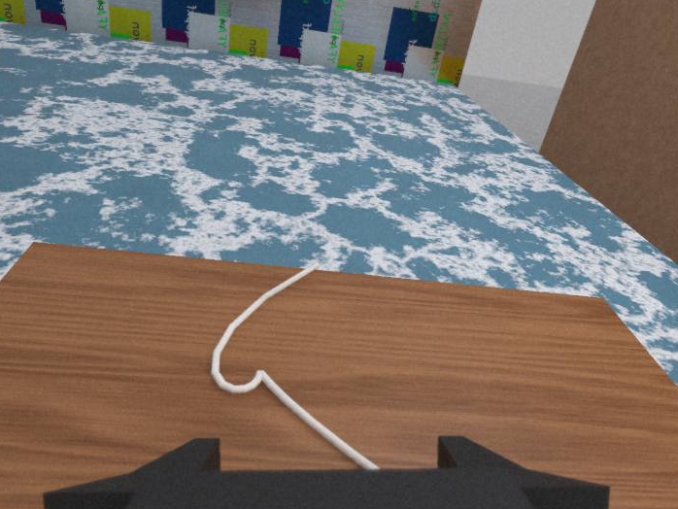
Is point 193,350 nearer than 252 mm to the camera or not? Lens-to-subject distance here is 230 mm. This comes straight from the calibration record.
Yes
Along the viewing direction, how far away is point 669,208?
648 mm
